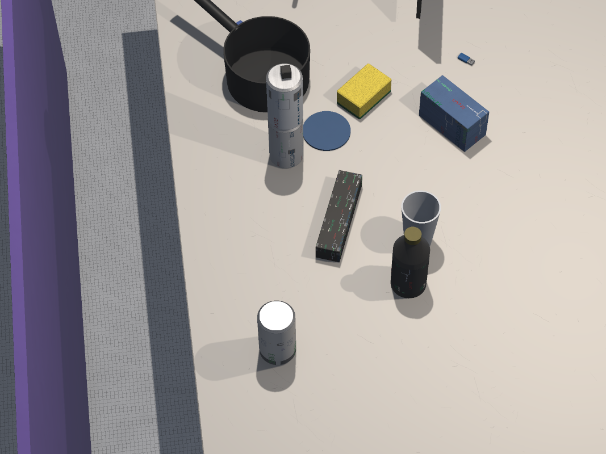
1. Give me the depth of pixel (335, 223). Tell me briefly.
2.89 m.
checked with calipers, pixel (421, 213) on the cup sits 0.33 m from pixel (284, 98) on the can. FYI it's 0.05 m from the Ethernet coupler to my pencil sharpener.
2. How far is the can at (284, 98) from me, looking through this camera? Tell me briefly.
2.81 m.
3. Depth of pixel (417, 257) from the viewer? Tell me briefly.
The depth is 2.74 m.
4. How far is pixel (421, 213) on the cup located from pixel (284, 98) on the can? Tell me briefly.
The stated value is 0.33 m.
